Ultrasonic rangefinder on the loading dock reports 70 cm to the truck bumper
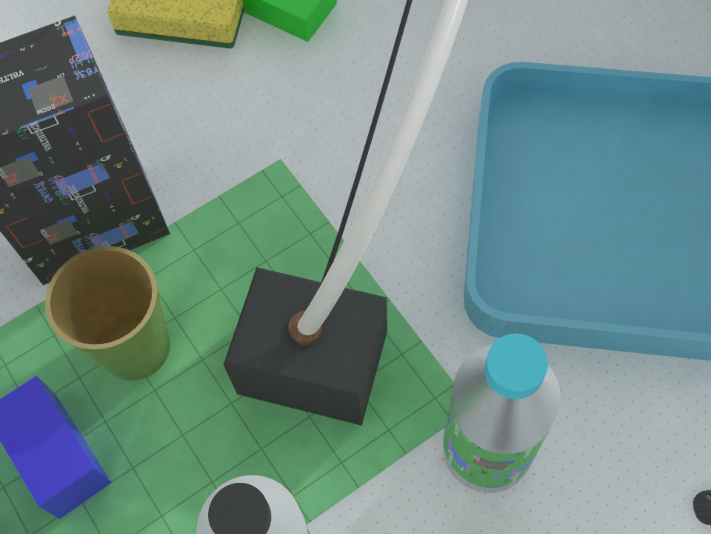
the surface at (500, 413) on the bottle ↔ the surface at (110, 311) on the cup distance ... 29 cm
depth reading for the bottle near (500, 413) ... 50 cm
